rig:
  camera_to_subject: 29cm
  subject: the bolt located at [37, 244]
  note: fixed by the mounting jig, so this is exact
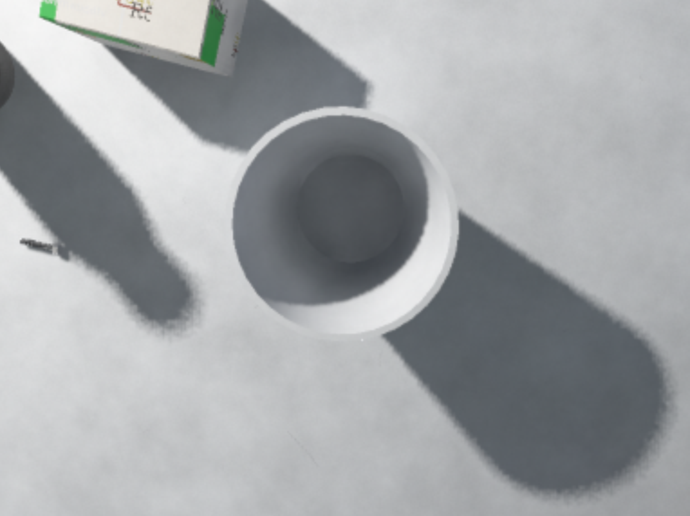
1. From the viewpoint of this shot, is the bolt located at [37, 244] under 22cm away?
no
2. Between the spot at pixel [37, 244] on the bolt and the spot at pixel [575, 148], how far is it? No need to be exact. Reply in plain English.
I get 23cm.
